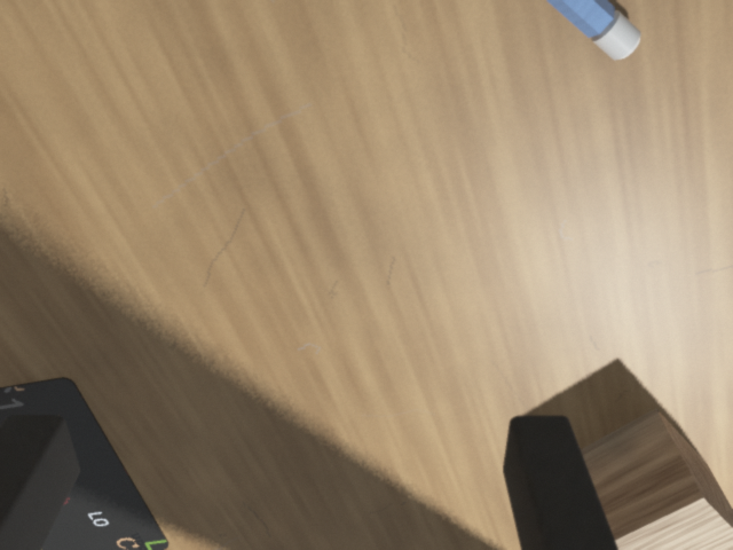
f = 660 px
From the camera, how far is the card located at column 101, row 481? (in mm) 226 mm
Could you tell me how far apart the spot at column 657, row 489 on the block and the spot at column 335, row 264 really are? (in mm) 114 mm
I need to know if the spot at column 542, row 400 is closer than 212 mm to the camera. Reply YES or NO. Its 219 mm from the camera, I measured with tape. NO
